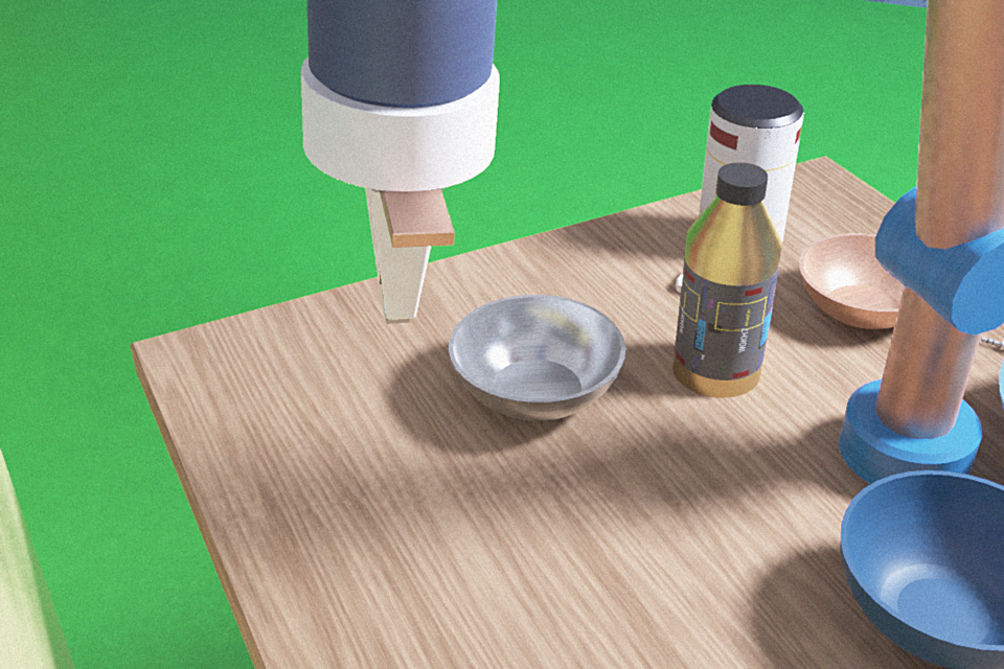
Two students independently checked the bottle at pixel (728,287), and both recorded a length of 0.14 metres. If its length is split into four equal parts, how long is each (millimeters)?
35 millimetres.
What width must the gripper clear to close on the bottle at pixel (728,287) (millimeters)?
Approximately 51 millimetres.
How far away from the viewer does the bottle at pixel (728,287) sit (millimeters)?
Approximately 654 millimetres.
